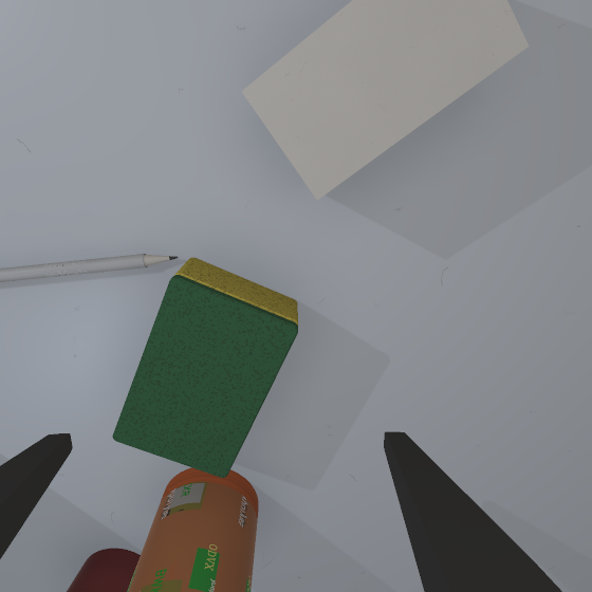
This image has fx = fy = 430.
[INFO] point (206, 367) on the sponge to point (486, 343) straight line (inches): 6.6
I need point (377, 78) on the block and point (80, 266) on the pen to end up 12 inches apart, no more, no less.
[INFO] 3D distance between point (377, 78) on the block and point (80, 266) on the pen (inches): 7
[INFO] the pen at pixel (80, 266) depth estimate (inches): 9.3
